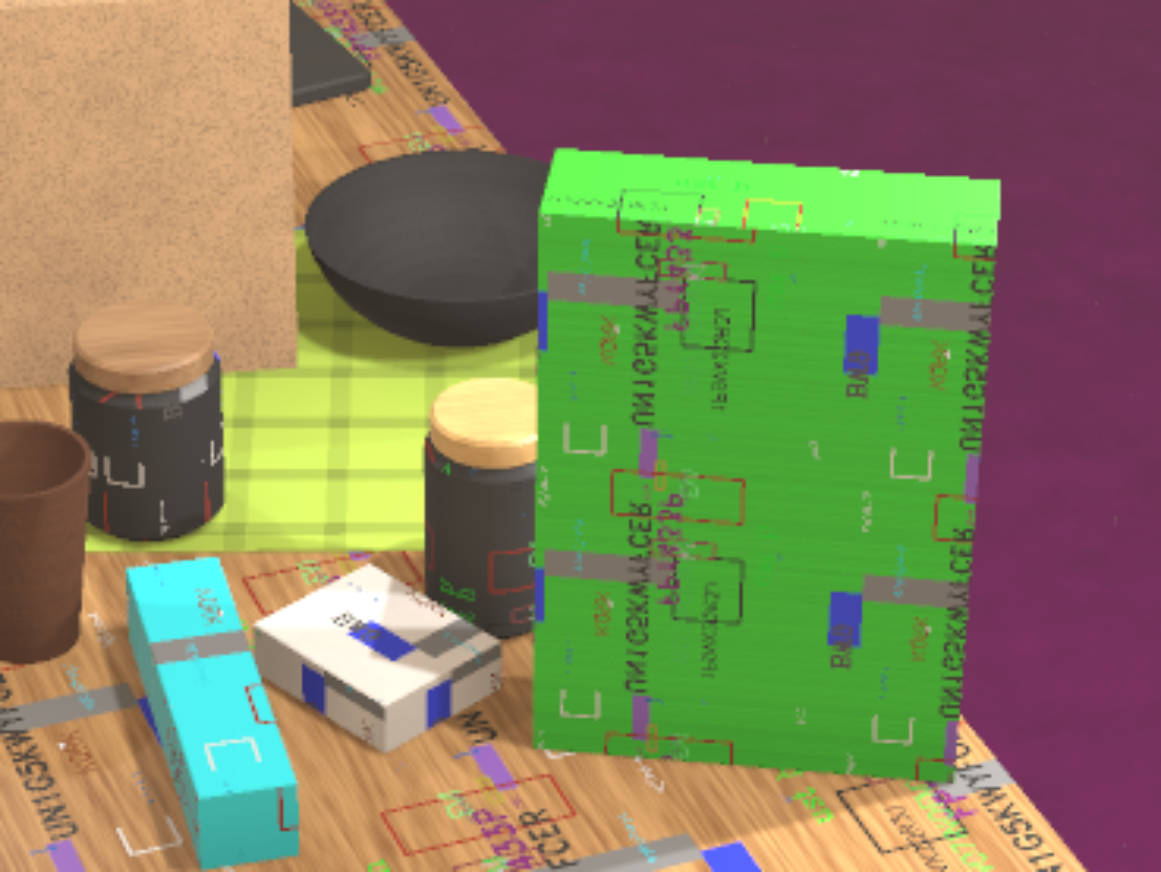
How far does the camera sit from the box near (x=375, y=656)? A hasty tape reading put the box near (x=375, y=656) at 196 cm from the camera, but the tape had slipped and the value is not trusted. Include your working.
Physical span: about 9.7 cm
Edges: (290, 605), (460, 707)
Apparent span = sqrt((460 - 290)^2 + (707 - 605)^2) = 198 px
Focal length: about 4130 px
Distance = focal length * physical span / apparent span = 4130 * 9.7 / 198 = 202.3 cm
